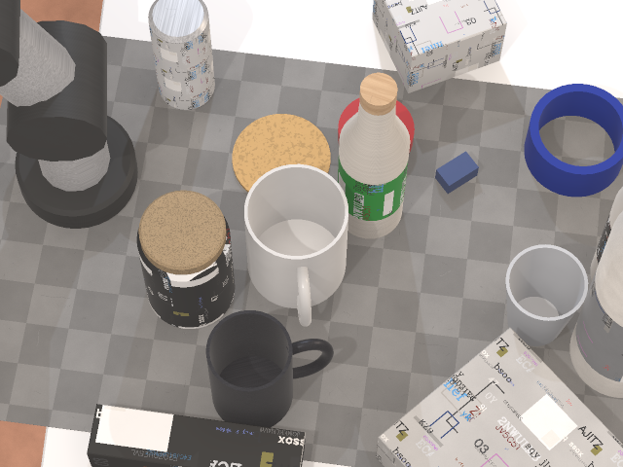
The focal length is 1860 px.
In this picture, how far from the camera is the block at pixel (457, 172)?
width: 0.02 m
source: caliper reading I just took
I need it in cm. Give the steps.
True size = 2.0 cm (your figure)
Endpoints: (450, 161), (463, 183)
Size in pixels = √((463 - 450)² + (183 - 161)²) = 26 px
Distance from the camera = focal length × true size / size in pixels = 1860 × 2.0 / 26 = 143.1 cm
